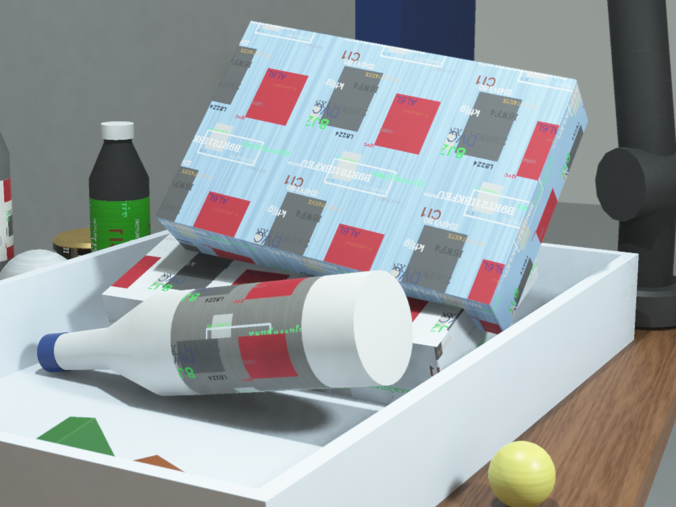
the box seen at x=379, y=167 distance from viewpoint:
1031 mm.
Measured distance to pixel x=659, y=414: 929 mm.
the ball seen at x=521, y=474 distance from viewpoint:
755 mm.
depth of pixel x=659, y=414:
929 mm.
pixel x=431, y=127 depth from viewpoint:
974 mm.
